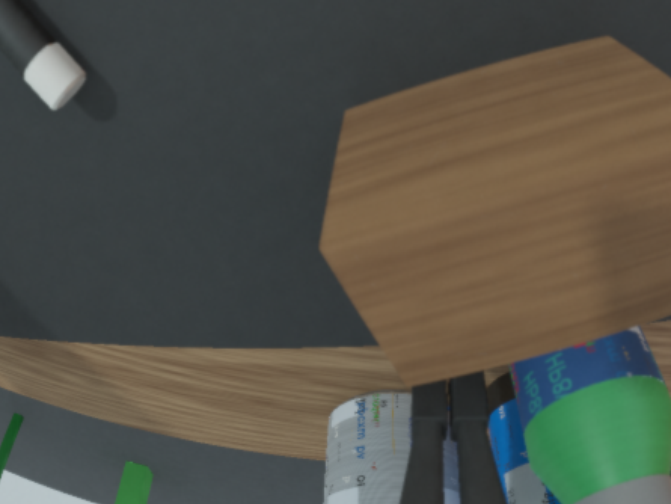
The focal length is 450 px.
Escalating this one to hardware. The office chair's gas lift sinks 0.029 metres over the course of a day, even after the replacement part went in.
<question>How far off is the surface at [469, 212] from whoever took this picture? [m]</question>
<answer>About 0.067 m from the camera.</answer>
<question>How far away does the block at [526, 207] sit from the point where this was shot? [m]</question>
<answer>About 0.066 m from the camera.</answer>
